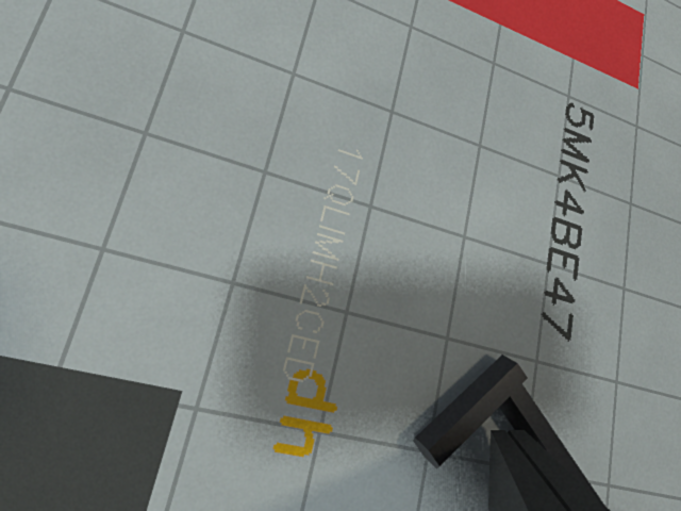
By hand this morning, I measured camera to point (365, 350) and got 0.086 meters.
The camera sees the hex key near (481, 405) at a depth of 0.084 meters.
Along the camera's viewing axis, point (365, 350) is 0.086 meters out.
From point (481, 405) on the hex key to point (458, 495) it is 0.021 meters.
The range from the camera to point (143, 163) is 0.08 meters.
